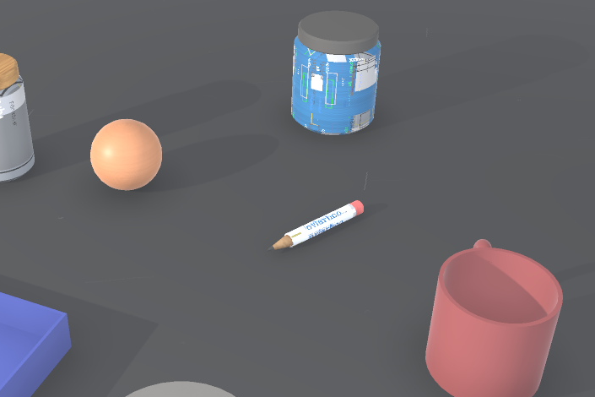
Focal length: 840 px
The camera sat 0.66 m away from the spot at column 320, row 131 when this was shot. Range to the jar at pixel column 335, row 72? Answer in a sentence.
The camera depth at the jar at pixel column 335, row 72 is 0.629 m.

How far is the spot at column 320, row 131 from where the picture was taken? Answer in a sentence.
The spot at column 320, row 131 is at a depth of 0.66 m.

